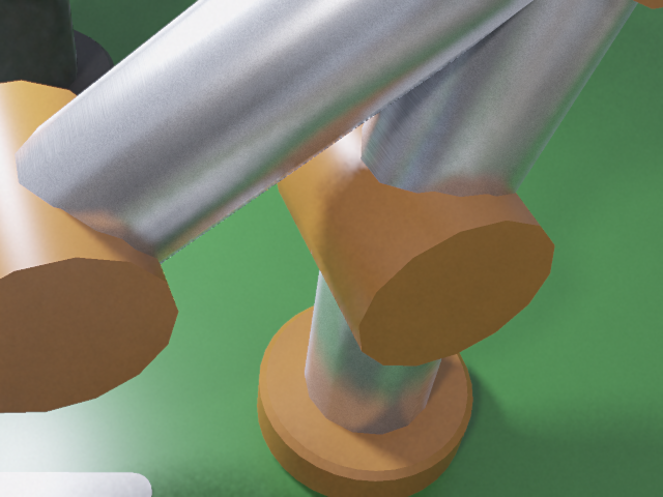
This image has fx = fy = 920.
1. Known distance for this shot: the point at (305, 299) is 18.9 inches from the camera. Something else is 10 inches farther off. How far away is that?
28.9 inches.
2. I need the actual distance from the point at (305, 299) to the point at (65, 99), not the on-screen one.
7.9 inches.
